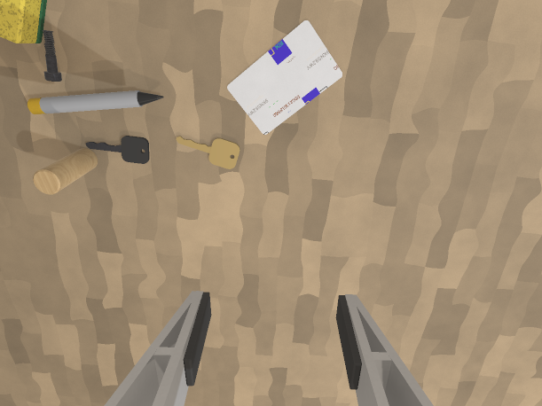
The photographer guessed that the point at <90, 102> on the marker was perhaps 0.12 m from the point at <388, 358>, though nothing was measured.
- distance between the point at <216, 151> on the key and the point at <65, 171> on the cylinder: 0.125 m
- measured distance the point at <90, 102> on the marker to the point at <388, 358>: 0.303 m
